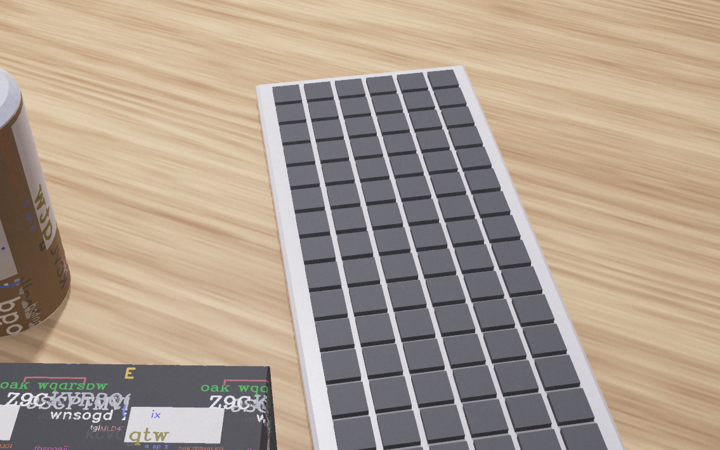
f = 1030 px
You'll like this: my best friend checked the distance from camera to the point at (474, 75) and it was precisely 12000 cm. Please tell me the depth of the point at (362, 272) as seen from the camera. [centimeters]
That's 50.5 cm.
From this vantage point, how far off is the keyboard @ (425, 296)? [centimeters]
Approximately 49.8 cm.
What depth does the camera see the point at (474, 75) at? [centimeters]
Roughly 65.6 cm. The 12000 cm figure must have the wrong number or unit.
